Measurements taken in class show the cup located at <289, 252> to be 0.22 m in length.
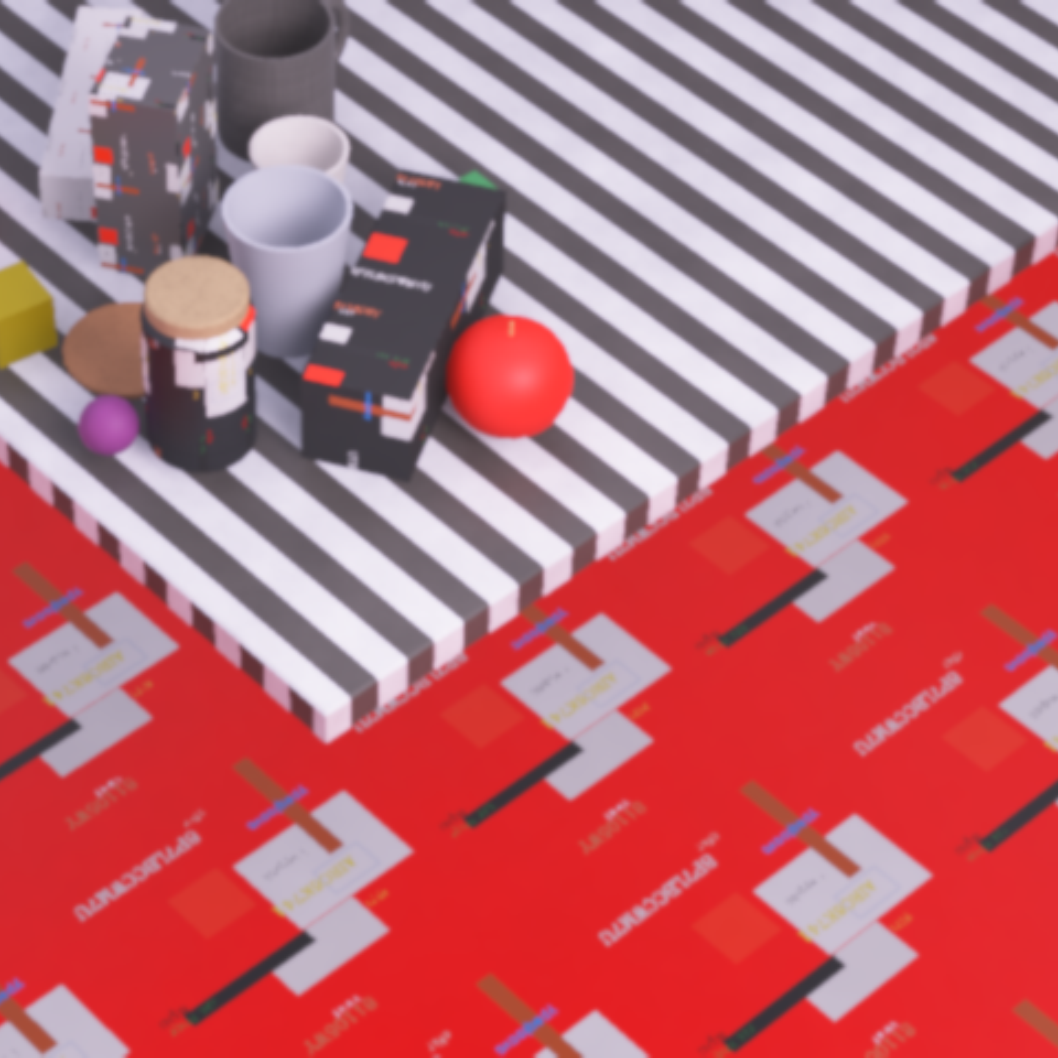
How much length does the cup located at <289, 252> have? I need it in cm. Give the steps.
Real size = 22.0 cm (as stated)
Answer: 22.0 cm
